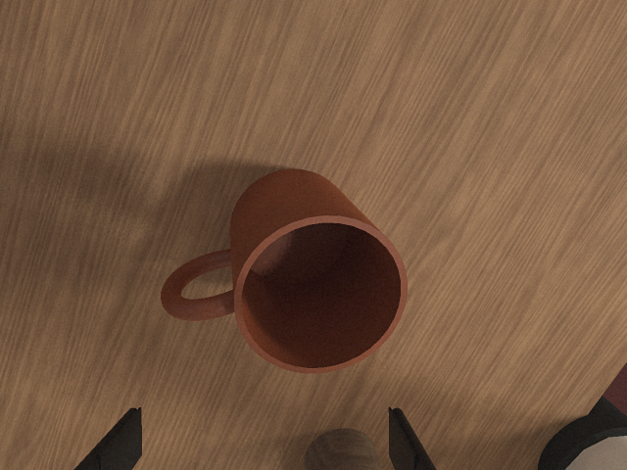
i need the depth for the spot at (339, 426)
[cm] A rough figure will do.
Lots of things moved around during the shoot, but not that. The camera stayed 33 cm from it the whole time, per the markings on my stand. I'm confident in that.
33
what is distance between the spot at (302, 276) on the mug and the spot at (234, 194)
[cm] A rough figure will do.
7
